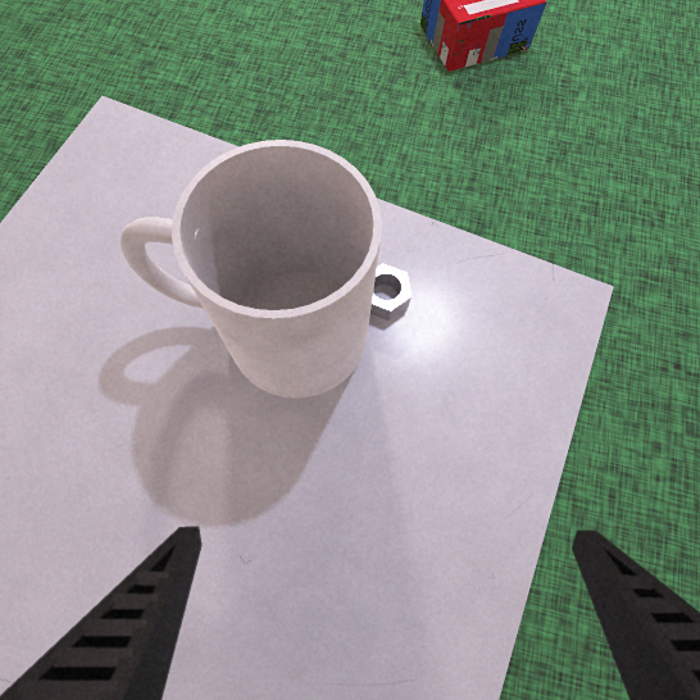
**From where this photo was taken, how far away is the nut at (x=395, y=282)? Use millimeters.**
294 mm

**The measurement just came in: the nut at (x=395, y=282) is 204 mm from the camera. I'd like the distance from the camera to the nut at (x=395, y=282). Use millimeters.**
204 mm

